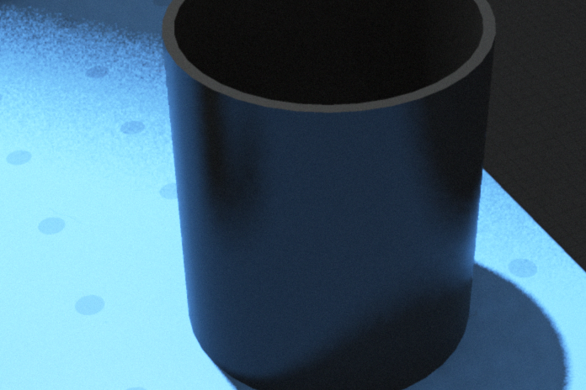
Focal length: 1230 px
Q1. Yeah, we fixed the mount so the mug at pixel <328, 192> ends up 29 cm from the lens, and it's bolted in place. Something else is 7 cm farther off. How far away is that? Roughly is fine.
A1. 36 cm

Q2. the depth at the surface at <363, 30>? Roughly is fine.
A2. 35 cm

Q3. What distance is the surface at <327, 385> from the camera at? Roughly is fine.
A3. 33 cm

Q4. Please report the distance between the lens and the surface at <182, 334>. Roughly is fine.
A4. 36 cm

